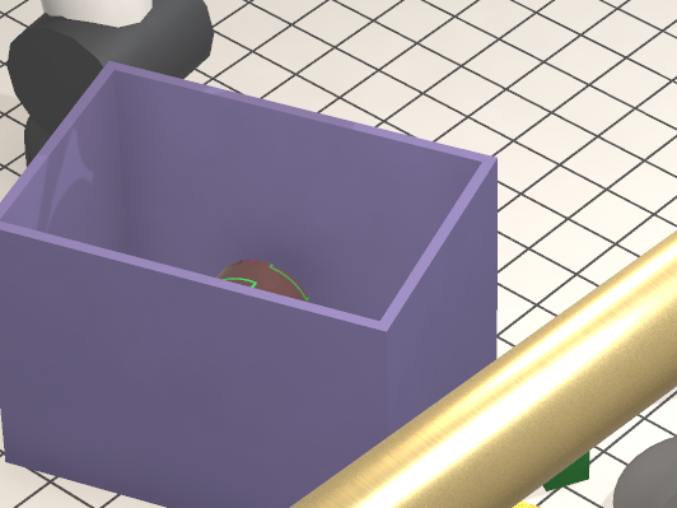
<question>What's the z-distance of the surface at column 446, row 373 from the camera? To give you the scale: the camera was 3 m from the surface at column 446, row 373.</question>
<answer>It's 3 m.</answer>
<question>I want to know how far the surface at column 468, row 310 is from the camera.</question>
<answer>The camera is 3.01 m from the surface at column 468, row 310.</answer>
